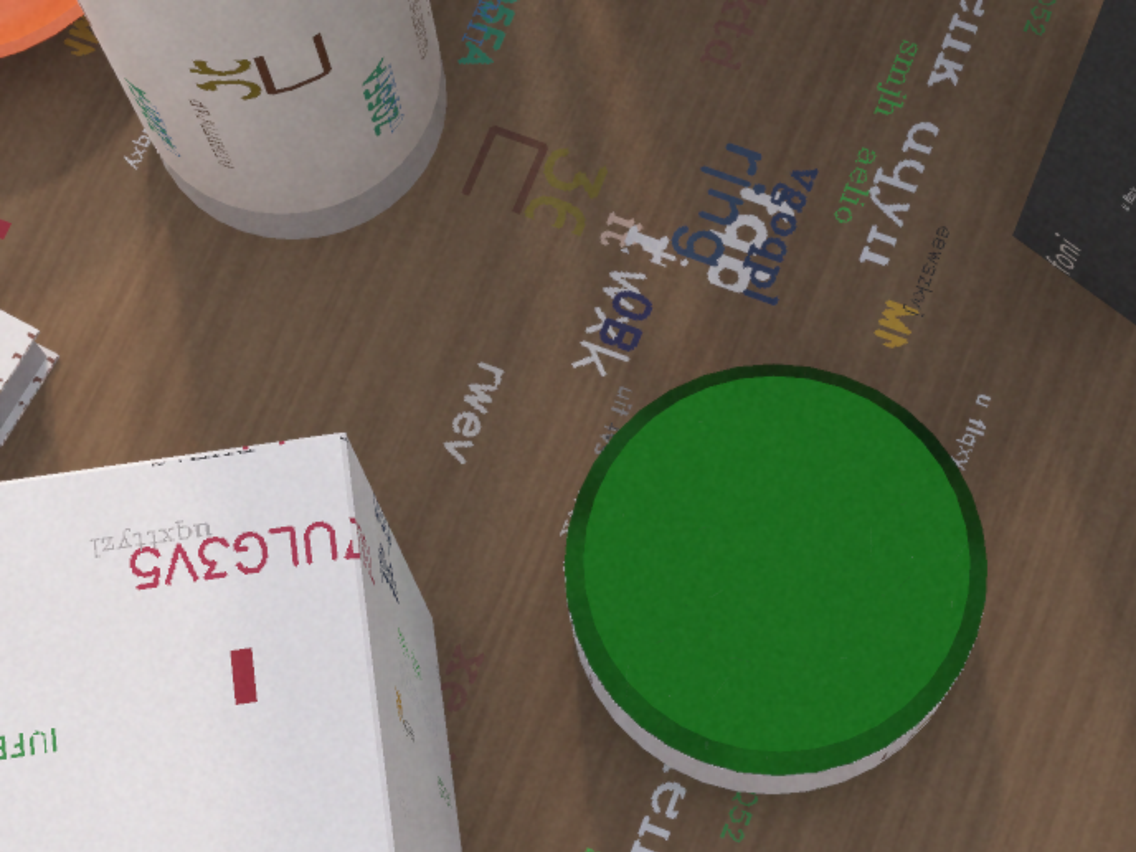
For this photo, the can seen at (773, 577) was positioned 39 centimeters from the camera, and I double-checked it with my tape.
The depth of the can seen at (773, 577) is 39 centimeters.
